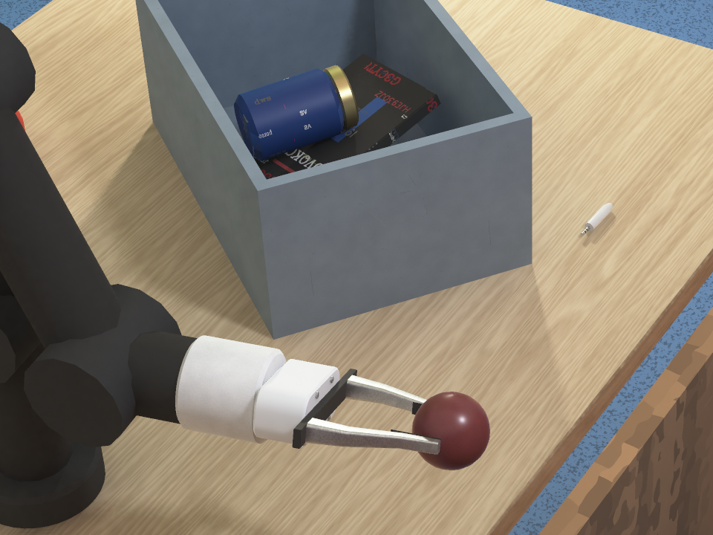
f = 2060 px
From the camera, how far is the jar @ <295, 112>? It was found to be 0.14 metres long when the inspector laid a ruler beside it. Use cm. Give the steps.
True size = 14.0 cm (given)
Edge pixels: (240, 131), (352, 93)
Apparent size = √((352 − 240)² + (131 − 93)²) = 118 px
Distance from the camera = focal length × true size ÷ apparent size = 2060 × 14.0 ÷ 118 = 244.4 cm
